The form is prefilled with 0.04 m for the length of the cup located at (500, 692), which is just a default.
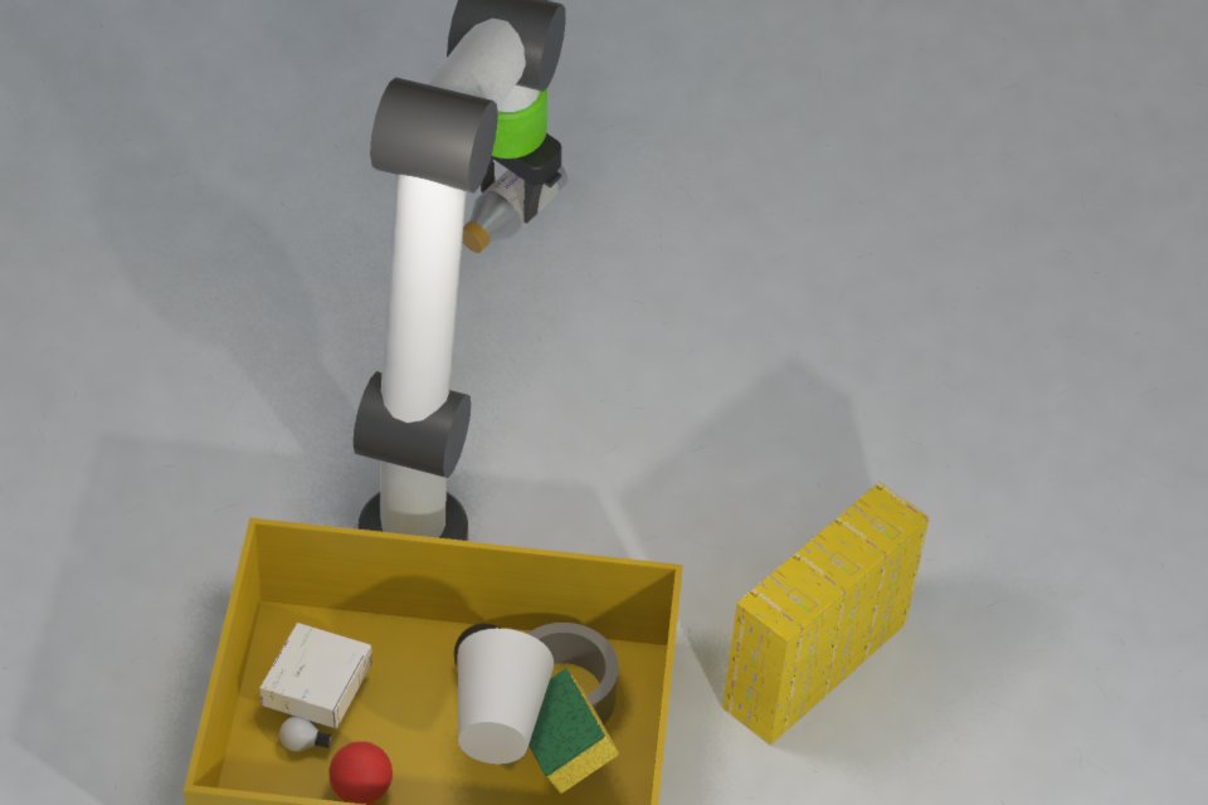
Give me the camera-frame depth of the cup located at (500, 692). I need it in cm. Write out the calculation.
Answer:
Real size ~ 11.6 cm
Edge pixels: (505, 629), (505, 762)
Size in the image = 762 - 629 = 133 px
Focal length ~ 2710 px
Depth = focal length * real size / size in the image = 2710 * 11.6 / 133 = 236.4 cm
